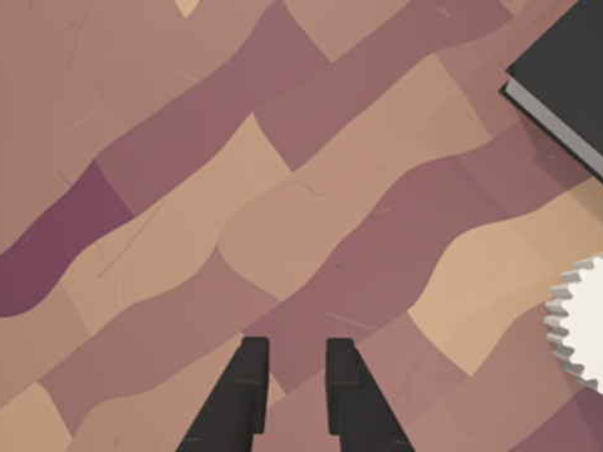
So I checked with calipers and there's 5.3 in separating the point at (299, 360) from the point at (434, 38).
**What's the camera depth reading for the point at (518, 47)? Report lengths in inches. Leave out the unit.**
8.7

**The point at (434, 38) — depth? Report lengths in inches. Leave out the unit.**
9

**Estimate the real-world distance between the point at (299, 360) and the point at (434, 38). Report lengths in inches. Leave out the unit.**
5.3

